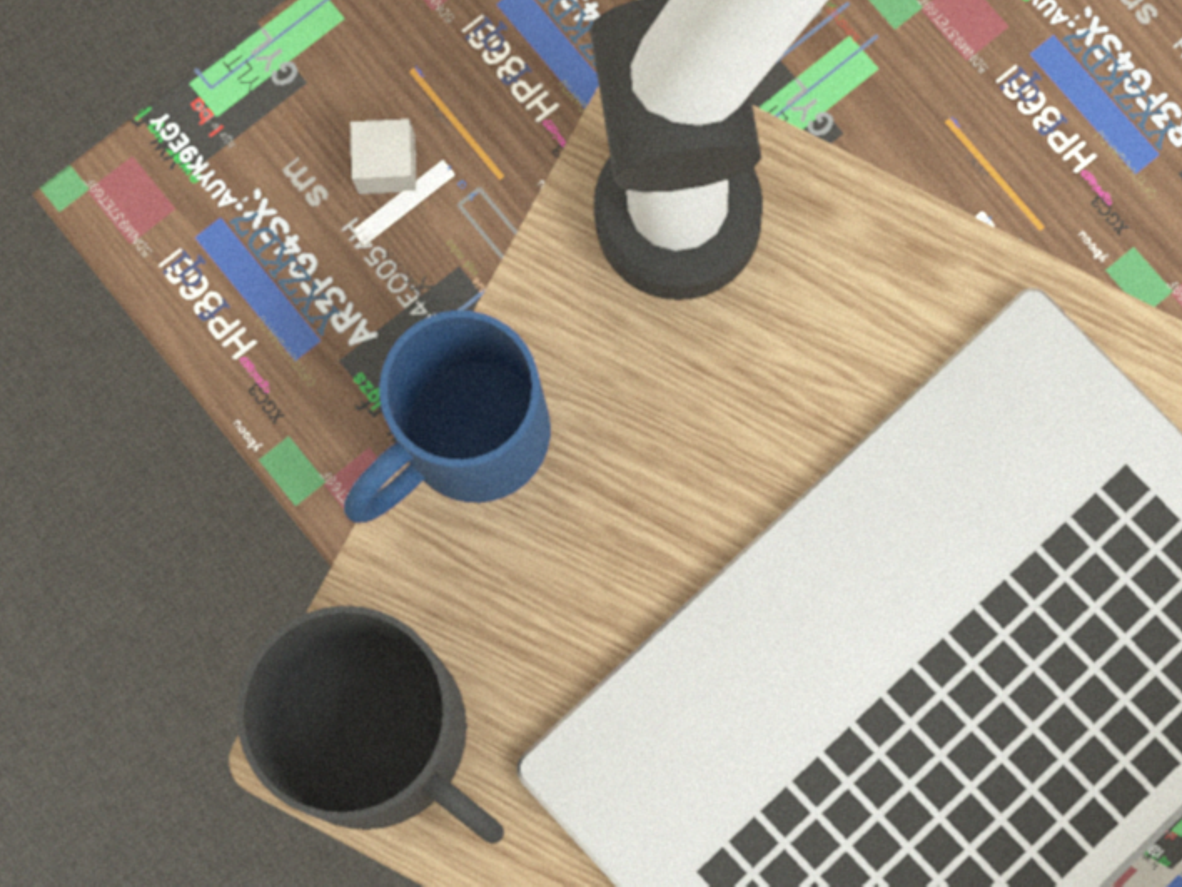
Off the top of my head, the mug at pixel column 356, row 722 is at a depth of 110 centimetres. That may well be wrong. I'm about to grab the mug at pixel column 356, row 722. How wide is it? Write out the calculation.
Distance from the camera ≈ 121.7 cm
Endpoints: (237, 705), (466, 729)
Apparent size = √((466 − 237)² + (729 − 705)²) = 230 px
Focal length ≈ 2900 px
Physical size = distance from the camera × apparent size / focal length = 121.7 × 230 / 2900 = 9.7 cm
